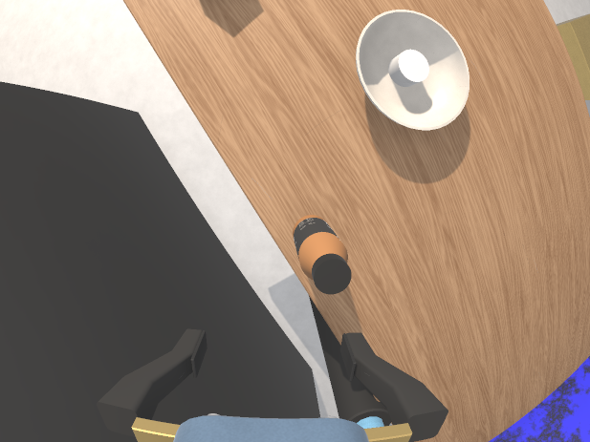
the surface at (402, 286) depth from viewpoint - 15.1 inches
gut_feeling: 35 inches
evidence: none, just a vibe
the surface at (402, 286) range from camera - 15.1 inches
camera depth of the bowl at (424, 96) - 12.8 inches
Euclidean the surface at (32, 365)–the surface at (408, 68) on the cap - 20.4 inches
